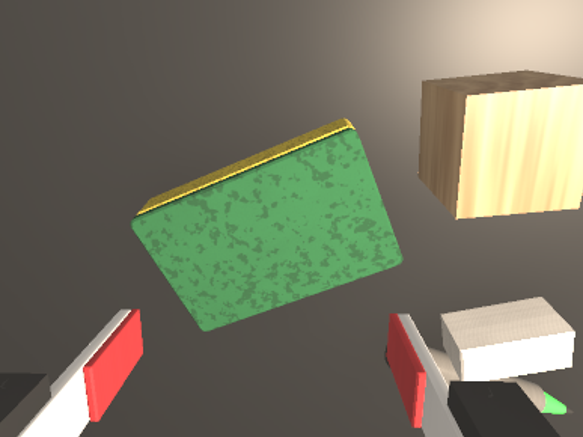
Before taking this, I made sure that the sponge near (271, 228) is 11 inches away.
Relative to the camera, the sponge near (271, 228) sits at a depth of 11 inches.
